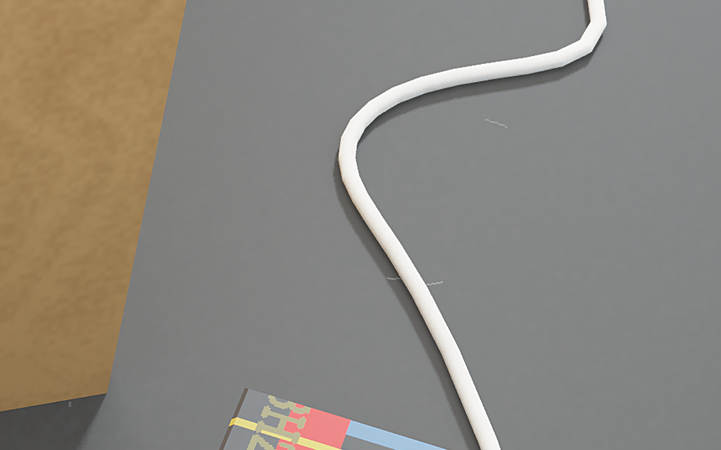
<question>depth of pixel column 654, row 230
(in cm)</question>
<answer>78.3</answer>
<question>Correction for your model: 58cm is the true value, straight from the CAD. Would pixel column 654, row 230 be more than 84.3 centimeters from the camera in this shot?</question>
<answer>No</answer>
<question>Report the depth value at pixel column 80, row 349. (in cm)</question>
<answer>51.1</answer>
